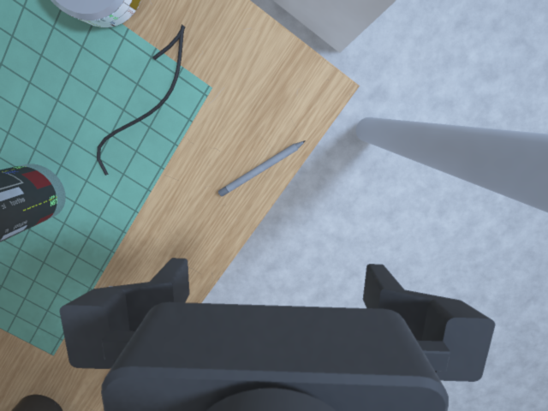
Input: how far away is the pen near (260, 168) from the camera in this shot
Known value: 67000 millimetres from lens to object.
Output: That 67000 millimetres doesn't fit this picture. I'd estimate 348 millimetres.
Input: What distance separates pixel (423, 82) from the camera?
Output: Roughly 1148 millimetres.
